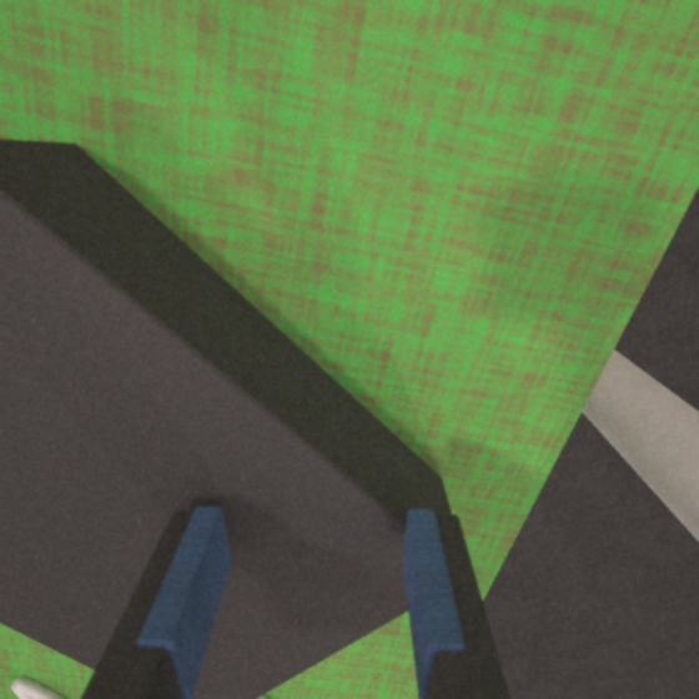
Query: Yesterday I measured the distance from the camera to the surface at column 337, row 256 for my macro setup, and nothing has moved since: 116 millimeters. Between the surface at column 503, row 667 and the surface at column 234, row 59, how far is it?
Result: 1362 millimeters
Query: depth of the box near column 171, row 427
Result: 93 millimeters
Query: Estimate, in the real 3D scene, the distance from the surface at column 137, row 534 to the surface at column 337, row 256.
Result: 90 millimeters
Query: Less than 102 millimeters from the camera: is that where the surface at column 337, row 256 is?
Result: no
